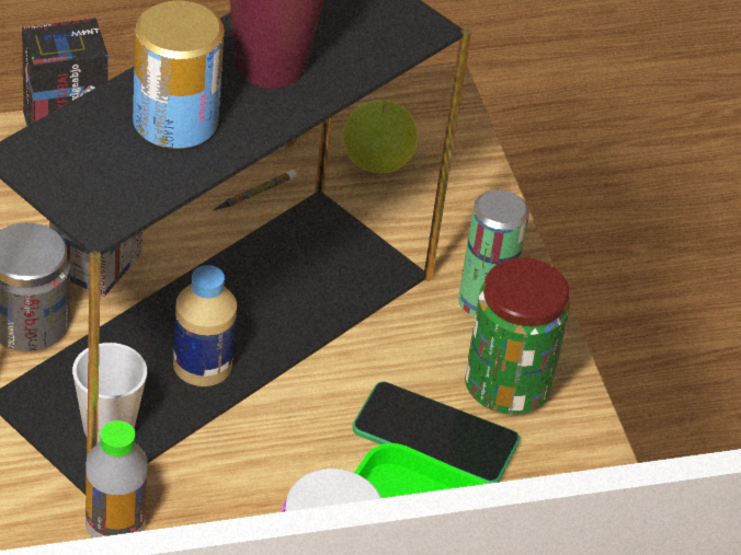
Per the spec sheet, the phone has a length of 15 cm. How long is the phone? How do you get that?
Real span ≈ 15.0 cm (given)
So the length is 15.0 cm.
